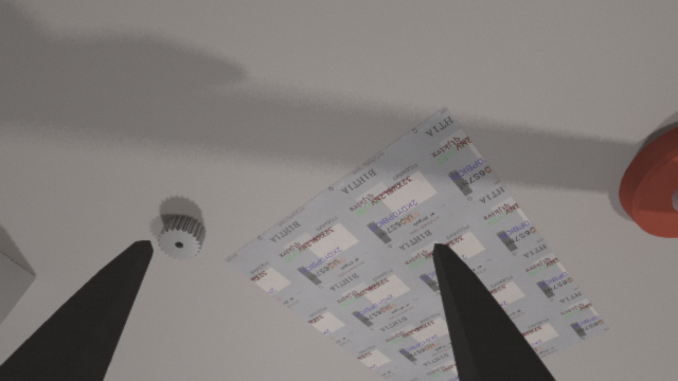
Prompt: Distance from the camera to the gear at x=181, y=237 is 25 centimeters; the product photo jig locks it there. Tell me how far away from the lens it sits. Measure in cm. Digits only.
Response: 25

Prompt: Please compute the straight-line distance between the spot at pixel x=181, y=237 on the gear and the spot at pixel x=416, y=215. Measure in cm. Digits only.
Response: 13.8

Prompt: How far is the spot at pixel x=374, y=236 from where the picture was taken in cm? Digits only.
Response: 26.9

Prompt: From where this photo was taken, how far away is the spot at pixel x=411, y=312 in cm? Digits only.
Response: 31

